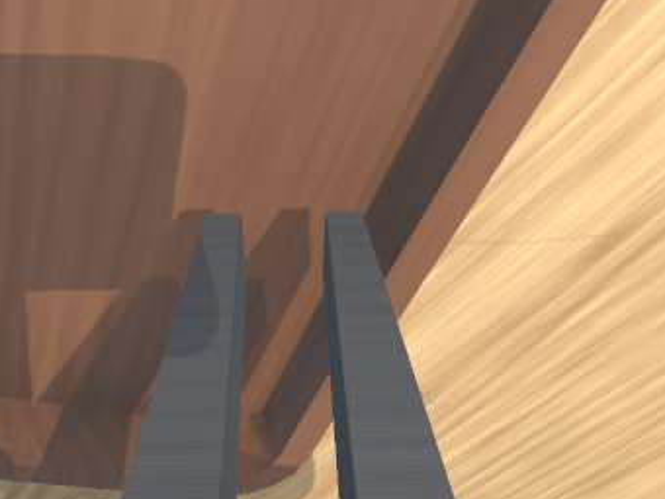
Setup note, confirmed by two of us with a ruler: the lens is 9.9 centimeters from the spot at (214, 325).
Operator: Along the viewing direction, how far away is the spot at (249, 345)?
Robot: 18.1 centimeters.
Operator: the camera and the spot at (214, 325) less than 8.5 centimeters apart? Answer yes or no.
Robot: No.
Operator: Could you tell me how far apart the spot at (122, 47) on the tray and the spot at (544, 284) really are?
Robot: 13.5 centimeters.
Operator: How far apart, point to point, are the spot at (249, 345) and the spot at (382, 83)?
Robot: 9 centimeters.
